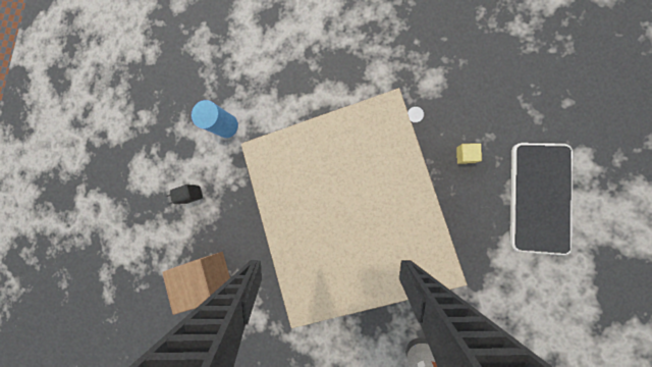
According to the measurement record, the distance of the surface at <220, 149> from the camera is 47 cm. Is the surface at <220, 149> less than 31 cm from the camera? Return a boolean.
False
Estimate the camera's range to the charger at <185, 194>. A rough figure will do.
43 cm.
